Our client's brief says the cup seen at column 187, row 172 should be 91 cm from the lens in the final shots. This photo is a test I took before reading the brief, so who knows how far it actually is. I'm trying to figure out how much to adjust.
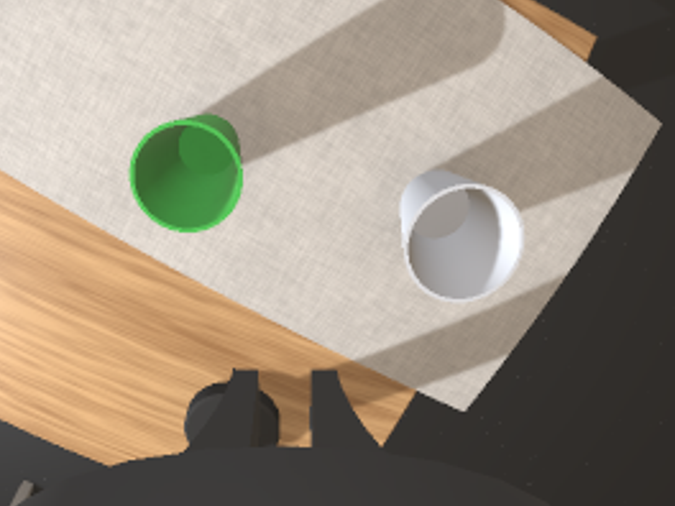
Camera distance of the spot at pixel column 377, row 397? 57.3 cm
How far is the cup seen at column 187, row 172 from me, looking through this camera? 46.9 cm
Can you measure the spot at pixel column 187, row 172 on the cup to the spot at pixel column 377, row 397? 27.3 cm
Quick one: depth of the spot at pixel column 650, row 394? 174.1 cm
